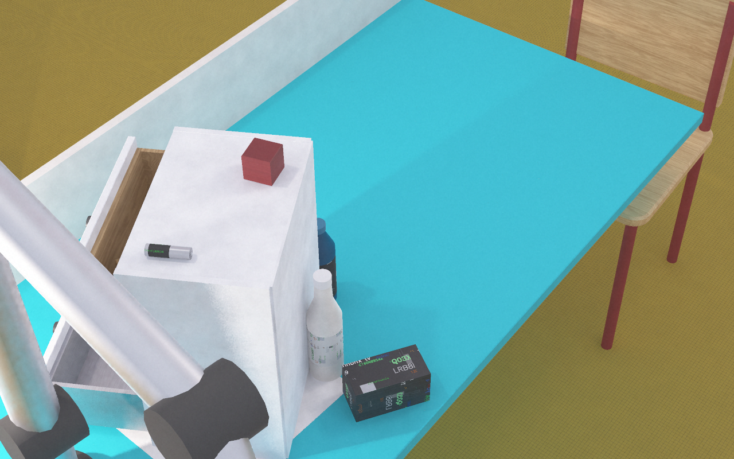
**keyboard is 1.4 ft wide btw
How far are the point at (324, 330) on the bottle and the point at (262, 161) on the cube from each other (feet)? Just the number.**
1.1

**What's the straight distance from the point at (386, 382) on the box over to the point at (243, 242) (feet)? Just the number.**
1.3

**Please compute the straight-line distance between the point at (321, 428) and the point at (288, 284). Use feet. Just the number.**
1

